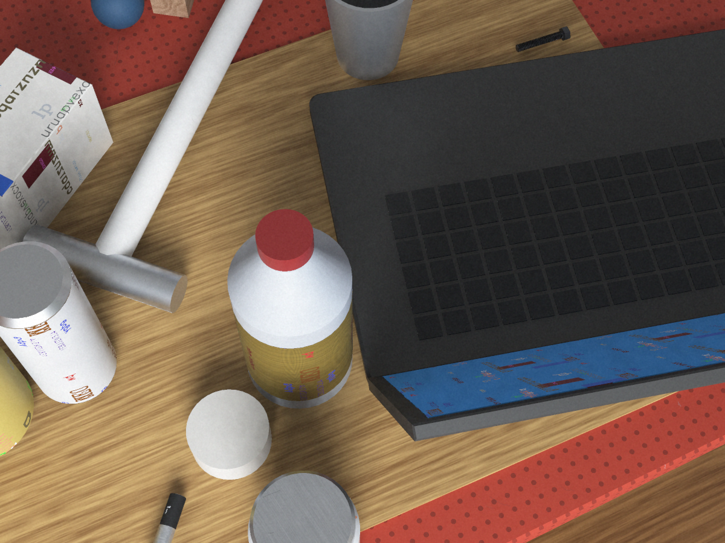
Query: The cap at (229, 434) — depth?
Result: 67.1 cm.
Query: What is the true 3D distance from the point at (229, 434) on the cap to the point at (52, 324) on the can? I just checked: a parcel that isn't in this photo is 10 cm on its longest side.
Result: 13.6 cm.
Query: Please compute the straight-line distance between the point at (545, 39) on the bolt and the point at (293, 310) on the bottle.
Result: 35.8 cm.
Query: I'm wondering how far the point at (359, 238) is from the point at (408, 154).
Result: 7.6 cm.
